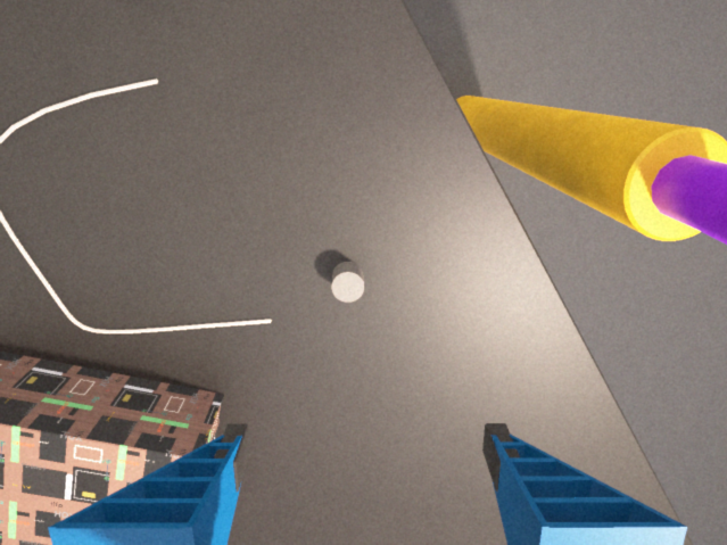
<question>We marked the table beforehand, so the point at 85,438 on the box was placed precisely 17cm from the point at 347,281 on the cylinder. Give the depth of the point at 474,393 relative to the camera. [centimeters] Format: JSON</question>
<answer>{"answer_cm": 36.7}</answer>
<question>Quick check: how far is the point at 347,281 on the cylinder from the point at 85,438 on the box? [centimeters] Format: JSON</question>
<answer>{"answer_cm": 17}</answer>
